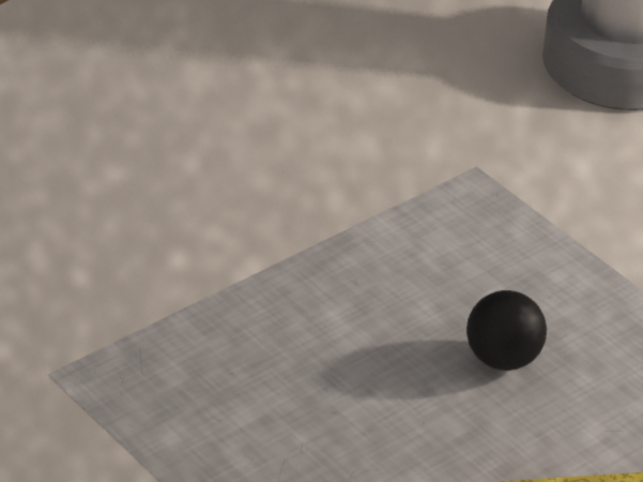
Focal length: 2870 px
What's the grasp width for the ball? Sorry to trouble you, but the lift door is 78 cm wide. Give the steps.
Depth ≈ 141.7 cm
Endpoints: (467, 330), (546, 330)
Apparent size = 546 - 467 = 79 px
Actual size = depth * apparent size / focal length = 141.7 * 79 / 2870 = 3.9 cm
